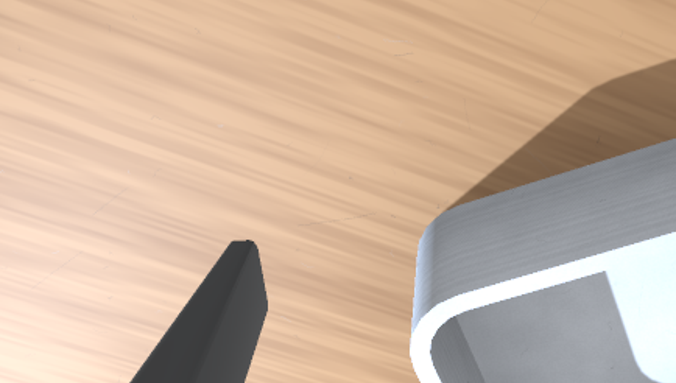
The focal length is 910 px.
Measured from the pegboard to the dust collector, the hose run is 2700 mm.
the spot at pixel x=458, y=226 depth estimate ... 291 mm
